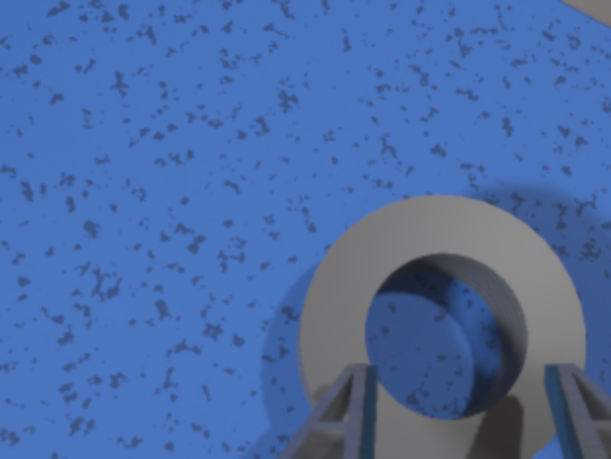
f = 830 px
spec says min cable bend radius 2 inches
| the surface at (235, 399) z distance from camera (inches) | 6.7 |
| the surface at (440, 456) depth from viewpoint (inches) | 5.9 |
